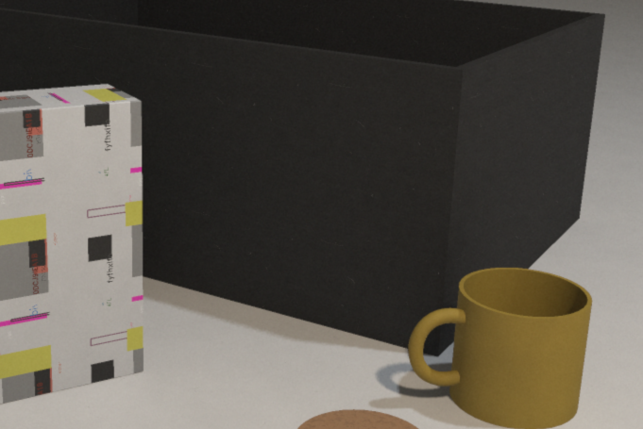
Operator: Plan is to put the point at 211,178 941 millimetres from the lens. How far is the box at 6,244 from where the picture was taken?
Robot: Roughly 653 millimetres.
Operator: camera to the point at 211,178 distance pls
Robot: Roughly 843 millimetres.
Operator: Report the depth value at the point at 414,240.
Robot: Roughly 768 millimetres.
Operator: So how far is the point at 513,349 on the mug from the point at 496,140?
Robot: Roughly 201 millimetres.
